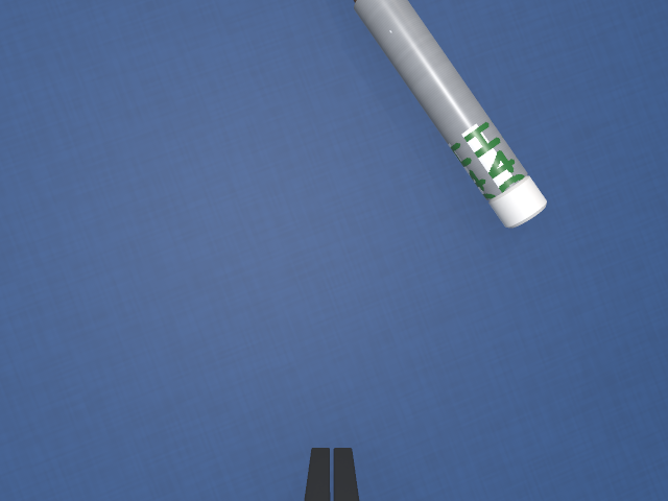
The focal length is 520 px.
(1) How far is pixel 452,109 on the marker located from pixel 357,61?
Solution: 3.4 cm
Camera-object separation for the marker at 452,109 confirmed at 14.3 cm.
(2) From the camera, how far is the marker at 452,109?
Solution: 14.3 cm
